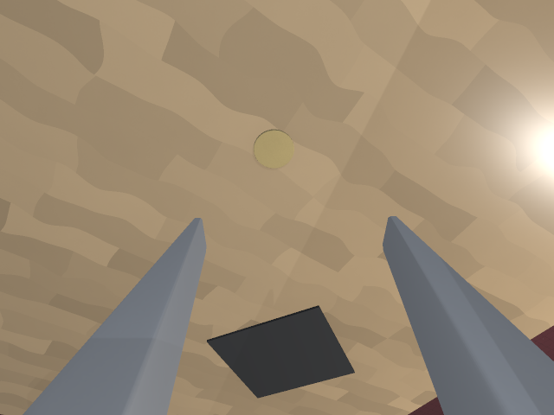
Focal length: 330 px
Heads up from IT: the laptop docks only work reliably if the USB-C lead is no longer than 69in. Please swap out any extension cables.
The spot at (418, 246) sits 4in from the camera.
